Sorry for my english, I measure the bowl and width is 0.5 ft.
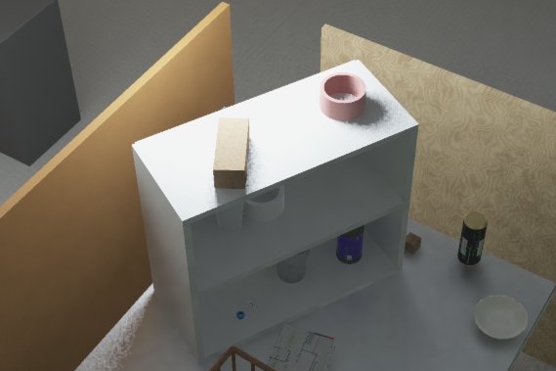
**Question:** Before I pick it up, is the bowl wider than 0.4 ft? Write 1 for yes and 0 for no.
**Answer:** 1

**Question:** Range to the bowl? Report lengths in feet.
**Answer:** 10.5 ft

